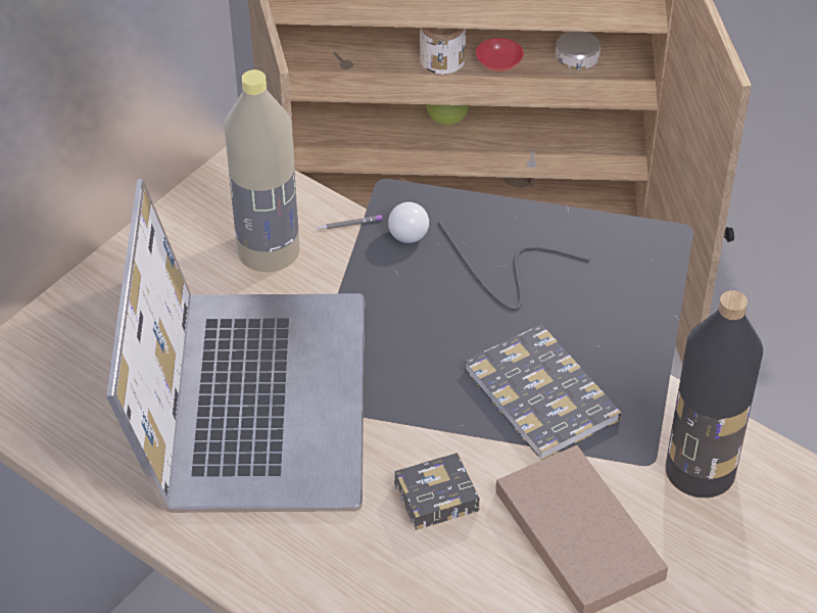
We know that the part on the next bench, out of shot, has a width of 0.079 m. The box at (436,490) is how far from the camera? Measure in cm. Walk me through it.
Actual span ~ 8.7 cm
Opposite edges: (402, 501), (470, 480)
Apparent span = sqrt((470 - 402)**2 + (501 - 480)**2) = 71 px
Focal length ~ 1750 px
Distance = focal length * actual span / apparent span = 1750 * 8.7 / 71 = 214.4 cm
